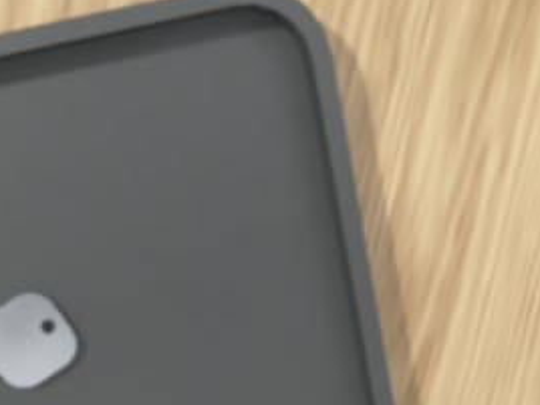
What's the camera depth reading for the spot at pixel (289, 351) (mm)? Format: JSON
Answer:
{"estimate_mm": 220}
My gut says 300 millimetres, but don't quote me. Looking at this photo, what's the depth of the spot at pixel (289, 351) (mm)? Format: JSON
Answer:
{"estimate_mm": 220}
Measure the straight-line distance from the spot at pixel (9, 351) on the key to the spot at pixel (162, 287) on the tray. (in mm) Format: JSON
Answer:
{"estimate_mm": 44}
